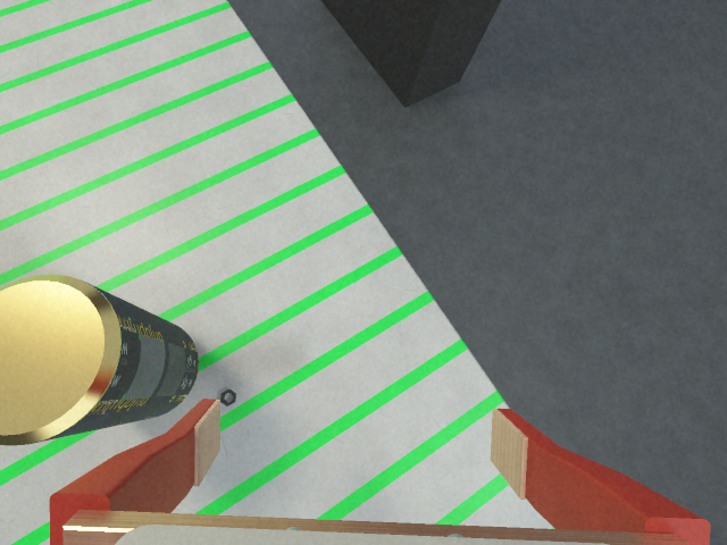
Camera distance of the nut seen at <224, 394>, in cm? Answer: 24
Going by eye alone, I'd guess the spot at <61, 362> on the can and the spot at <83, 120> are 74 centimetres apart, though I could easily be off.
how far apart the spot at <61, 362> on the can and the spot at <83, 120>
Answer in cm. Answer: 26
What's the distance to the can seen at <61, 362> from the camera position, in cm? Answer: 13
